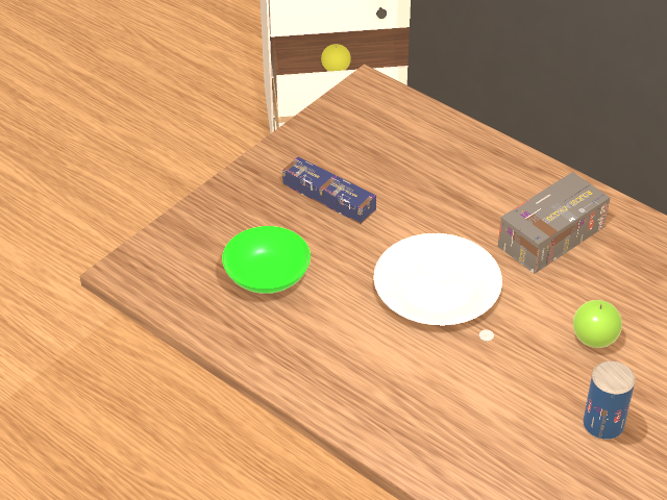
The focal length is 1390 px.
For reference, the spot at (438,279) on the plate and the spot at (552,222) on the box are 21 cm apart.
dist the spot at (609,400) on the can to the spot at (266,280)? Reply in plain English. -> 61 cm
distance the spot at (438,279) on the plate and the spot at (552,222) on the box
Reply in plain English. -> I get 21 cm.
